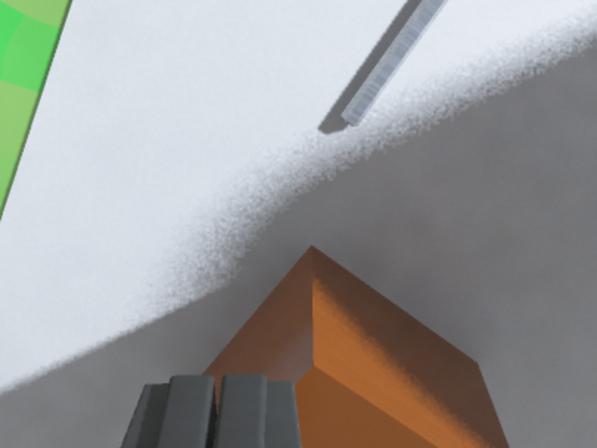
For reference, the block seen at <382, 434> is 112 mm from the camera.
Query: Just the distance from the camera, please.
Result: 112 mm.
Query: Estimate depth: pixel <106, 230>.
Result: Approximately 146 mm.
